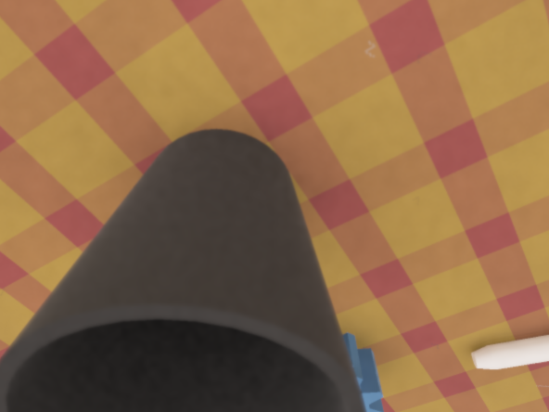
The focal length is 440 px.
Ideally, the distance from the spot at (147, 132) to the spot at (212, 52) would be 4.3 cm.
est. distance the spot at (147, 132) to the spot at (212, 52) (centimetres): 3.1
